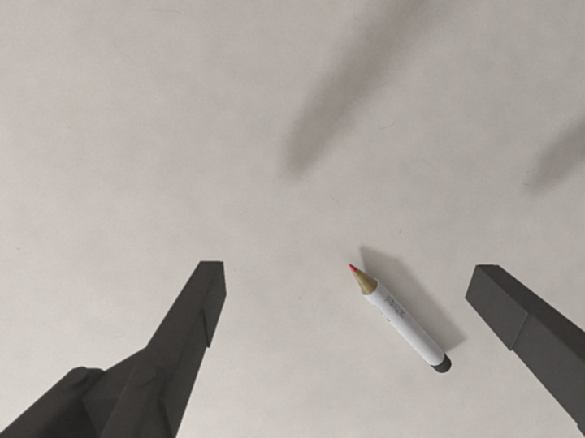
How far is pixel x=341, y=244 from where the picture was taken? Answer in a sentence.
Measured from the camera, pixel x=341, y=244 is 5.6 inches away.
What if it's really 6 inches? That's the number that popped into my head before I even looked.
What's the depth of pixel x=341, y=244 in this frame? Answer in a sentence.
Along the camera's viewing axis, pixel x=341, y=244 is 5.6 inches out.
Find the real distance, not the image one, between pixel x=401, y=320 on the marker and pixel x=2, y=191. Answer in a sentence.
A string stretched from pixel x=401, y=320 on the marker to pixel x=2, y=191 would measure 8.3 inches.
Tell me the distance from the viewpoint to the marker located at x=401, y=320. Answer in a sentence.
The marker located at x=401, y=320 is at a depth of 5.8 inches.
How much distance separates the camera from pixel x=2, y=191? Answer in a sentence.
The distance from the camera to pixel x=2, y=191 is 5.4 inches.
